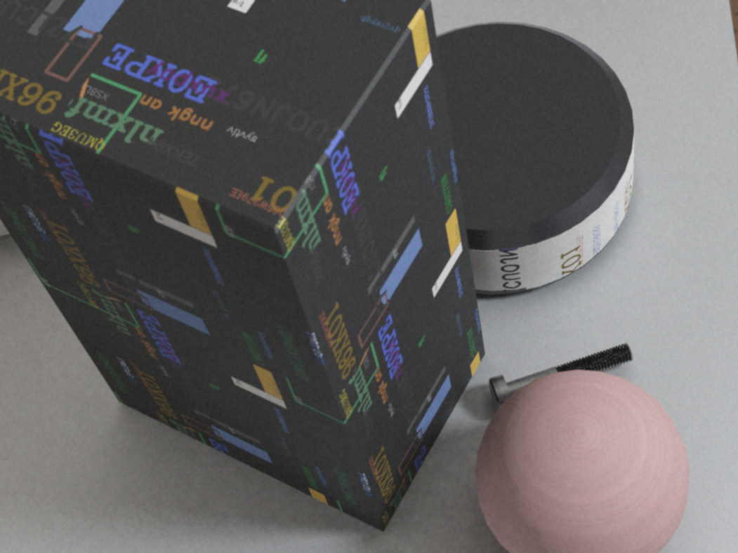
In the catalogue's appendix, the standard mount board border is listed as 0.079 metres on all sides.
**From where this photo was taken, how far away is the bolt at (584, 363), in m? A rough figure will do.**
0.44 metres or so.

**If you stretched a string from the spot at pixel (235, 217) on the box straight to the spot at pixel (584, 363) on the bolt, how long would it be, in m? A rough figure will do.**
They're about 0.18 metres apart.

